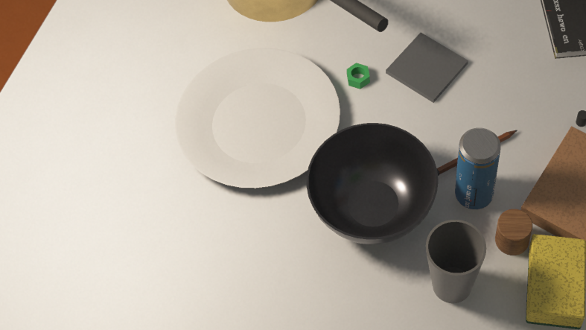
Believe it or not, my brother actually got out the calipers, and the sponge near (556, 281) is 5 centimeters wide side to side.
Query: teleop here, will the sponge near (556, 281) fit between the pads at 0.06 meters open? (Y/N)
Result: Y
